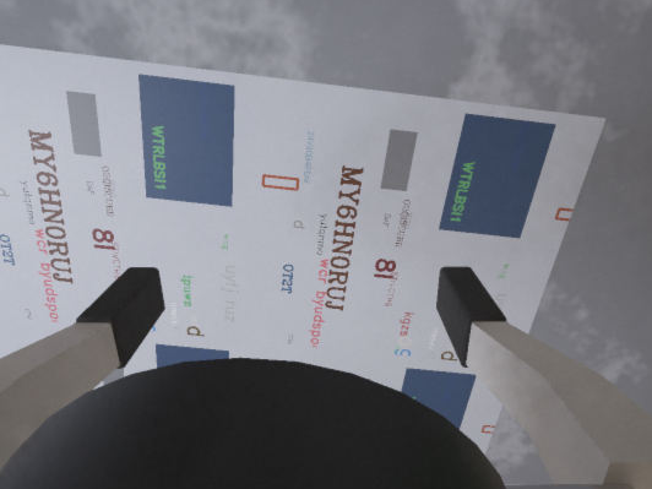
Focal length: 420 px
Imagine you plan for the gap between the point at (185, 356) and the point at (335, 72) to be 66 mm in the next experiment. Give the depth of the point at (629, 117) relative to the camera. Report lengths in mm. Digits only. 170
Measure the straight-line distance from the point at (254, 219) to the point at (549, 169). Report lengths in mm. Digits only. 132
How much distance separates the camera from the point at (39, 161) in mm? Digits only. 183
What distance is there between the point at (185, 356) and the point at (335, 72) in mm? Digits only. 162
